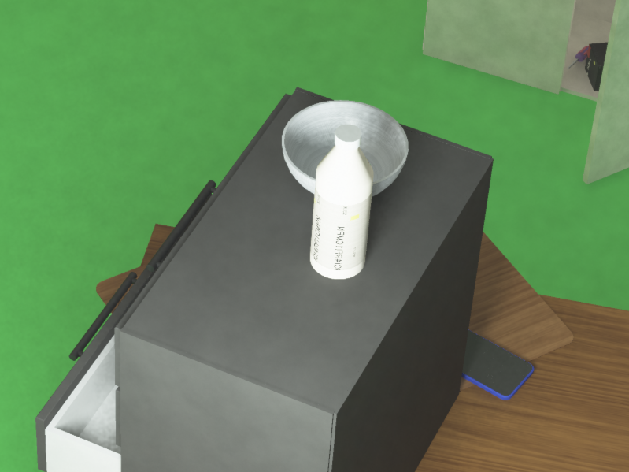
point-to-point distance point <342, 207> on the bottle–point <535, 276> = 1.66 meters
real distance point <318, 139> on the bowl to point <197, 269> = 0.25 meters
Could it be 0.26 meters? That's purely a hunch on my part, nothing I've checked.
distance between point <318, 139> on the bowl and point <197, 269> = 0.25 meters
